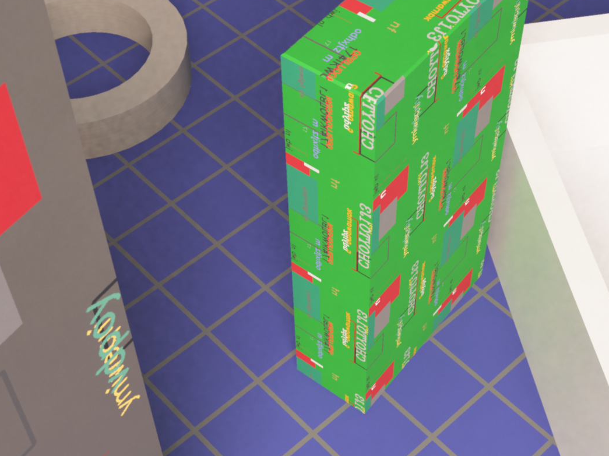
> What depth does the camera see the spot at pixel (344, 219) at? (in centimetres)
35.7 cm
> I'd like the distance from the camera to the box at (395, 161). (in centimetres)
33.9 cm
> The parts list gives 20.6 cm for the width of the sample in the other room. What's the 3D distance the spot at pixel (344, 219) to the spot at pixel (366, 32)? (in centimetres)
6.3 cm
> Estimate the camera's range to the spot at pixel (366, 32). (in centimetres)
32.5 cm
